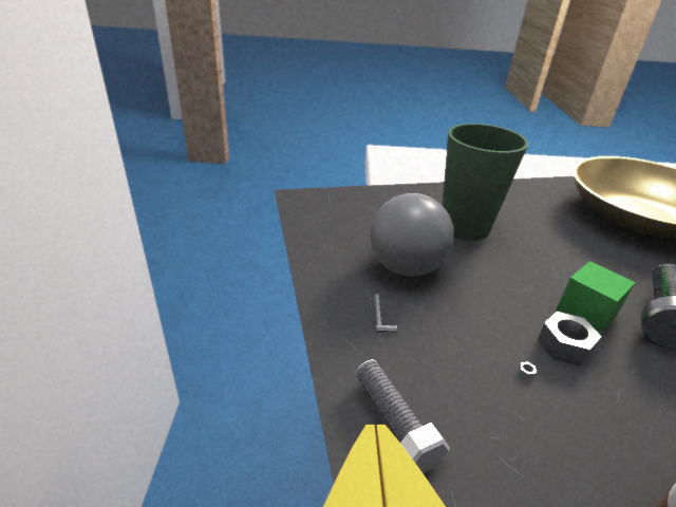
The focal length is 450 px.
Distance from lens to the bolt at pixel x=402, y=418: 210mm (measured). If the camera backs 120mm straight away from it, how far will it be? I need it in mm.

330

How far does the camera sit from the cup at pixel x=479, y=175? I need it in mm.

329

